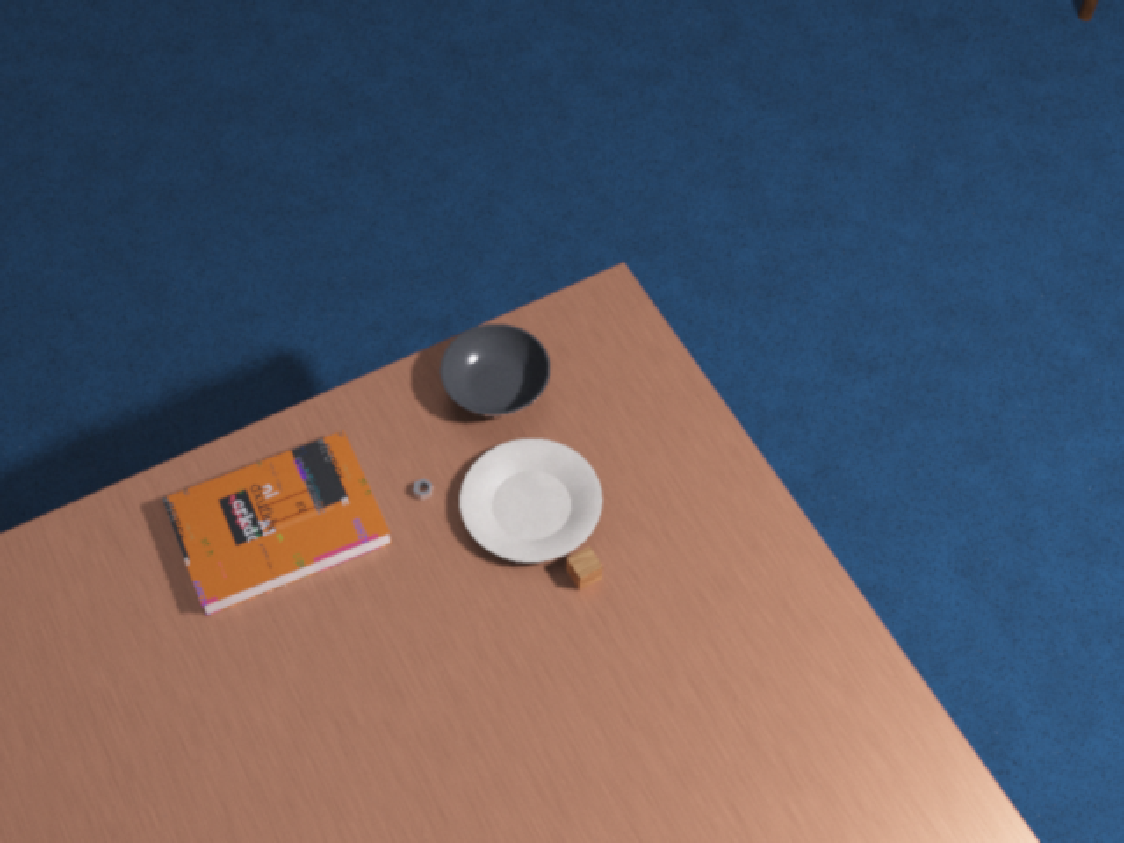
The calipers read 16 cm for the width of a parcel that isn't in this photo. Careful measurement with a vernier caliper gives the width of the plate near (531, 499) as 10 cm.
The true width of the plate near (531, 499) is 10 cm.
